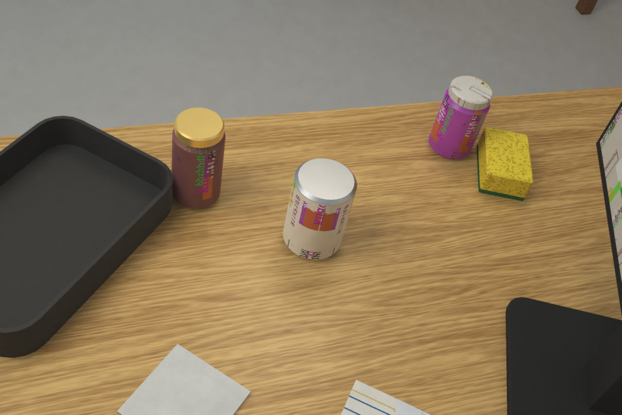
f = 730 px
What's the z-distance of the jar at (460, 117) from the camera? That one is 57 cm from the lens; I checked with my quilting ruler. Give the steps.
Depth = 57.0 cm (given)
No estimate is needed, so the answer is 57.0 cm.
